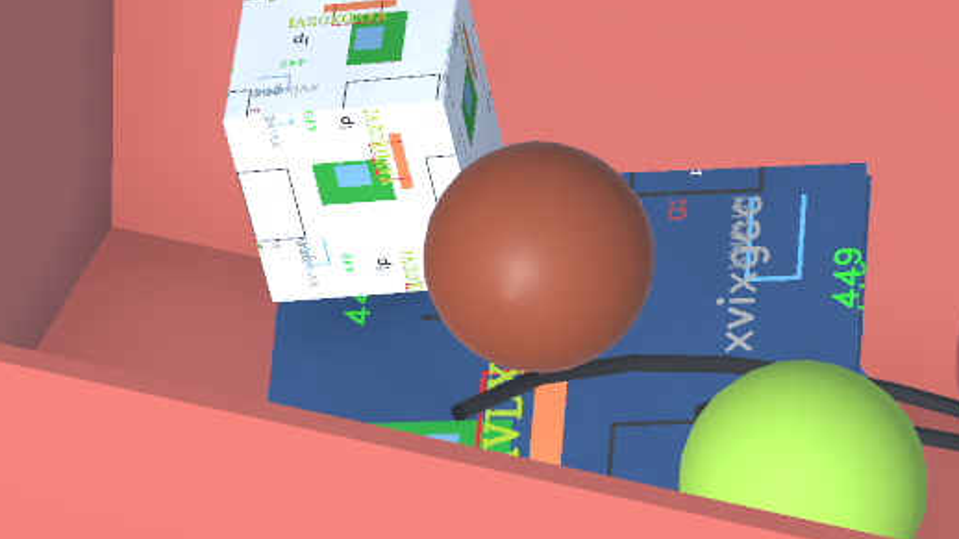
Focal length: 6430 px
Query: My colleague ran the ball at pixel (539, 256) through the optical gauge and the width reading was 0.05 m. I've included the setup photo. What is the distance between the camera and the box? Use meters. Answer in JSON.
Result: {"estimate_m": 1.46}
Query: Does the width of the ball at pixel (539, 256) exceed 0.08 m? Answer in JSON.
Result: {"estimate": false}
